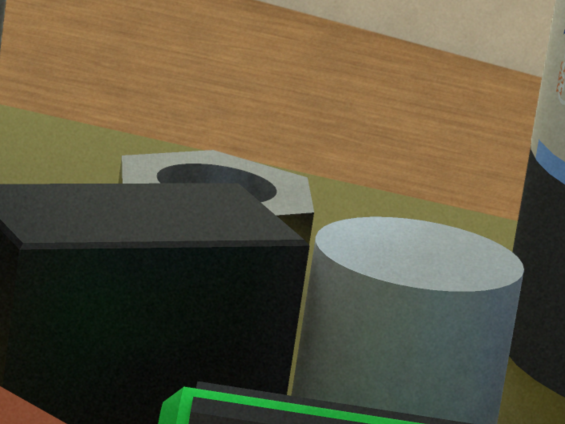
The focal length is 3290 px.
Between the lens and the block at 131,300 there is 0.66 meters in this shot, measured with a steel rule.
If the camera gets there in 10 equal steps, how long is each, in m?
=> 0.066 meters
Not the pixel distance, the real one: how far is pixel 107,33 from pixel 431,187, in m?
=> About 0.698 meters
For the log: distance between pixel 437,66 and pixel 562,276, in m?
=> About 4.138 meters
